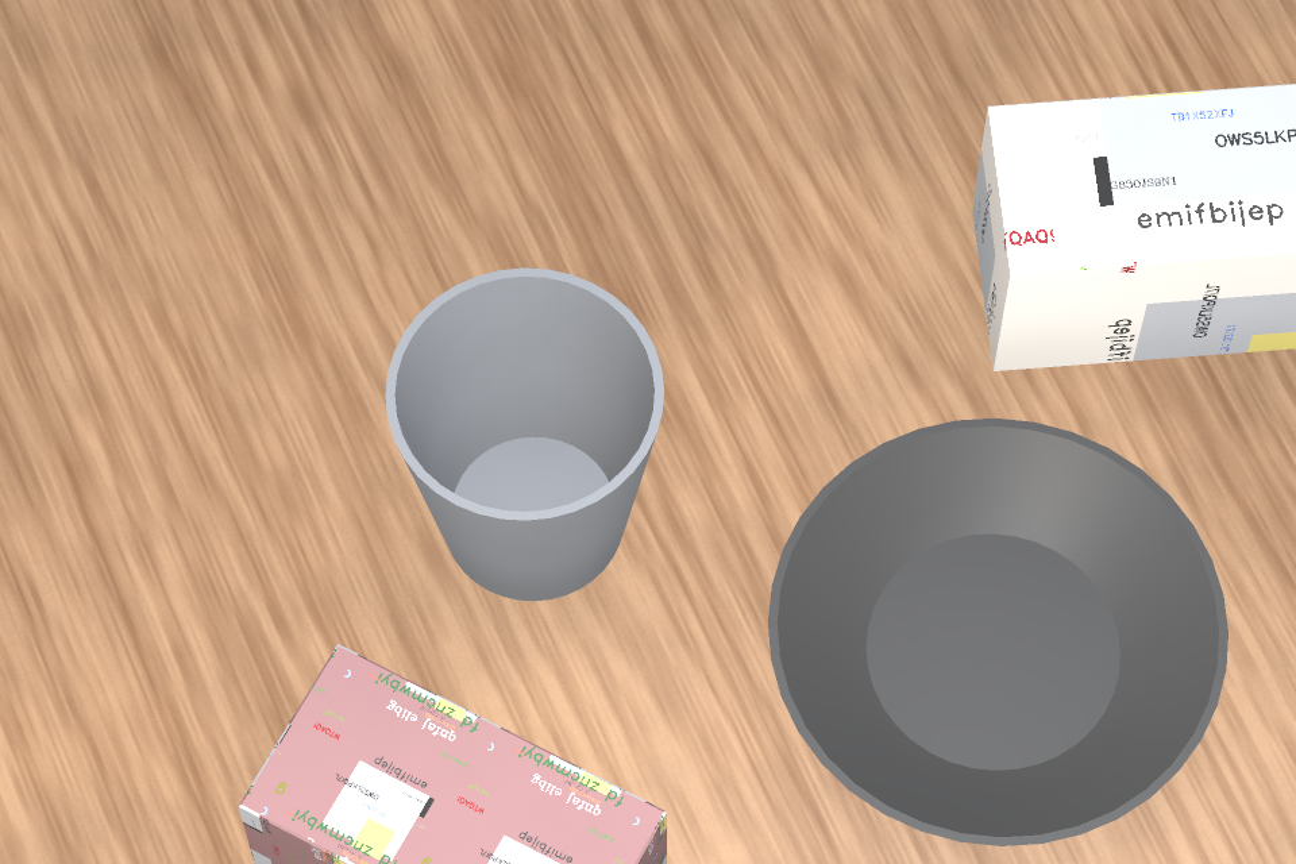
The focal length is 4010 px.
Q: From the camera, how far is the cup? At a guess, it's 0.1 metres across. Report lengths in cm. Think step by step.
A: Real size ≈ 8.5 cm
Edges: (417, 486), (659, 366)
Apparent size = √((659 - 417)² + (486 - 366)²) = 270 px
Distance from the camera = focal length · real size / apparent size = 4010 · 8.5 / 270 = 126.2 cm
